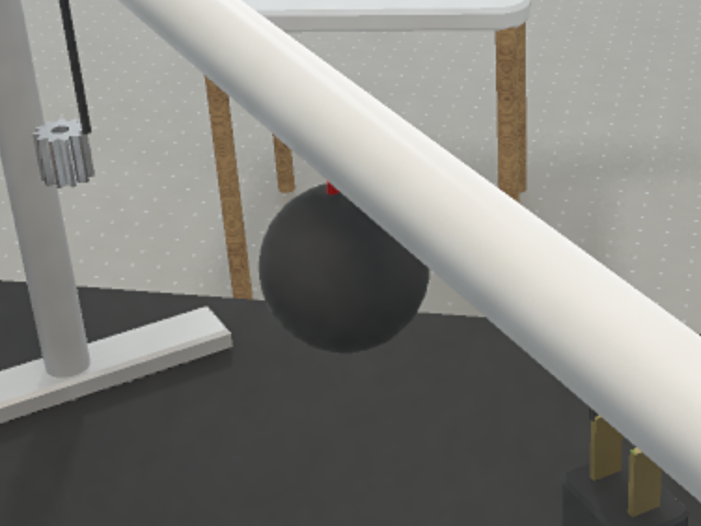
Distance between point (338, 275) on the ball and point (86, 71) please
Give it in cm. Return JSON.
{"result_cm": 269.8}
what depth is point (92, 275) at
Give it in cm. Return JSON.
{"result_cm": 229.6}
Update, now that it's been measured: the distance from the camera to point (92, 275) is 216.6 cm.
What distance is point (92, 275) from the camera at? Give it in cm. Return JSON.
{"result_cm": 216.6}
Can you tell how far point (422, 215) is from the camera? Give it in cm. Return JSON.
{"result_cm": 28.7}
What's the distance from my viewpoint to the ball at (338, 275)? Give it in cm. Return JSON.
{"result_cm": 33.8}
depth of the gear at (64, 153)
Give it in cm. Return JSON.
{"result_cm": 54.1}
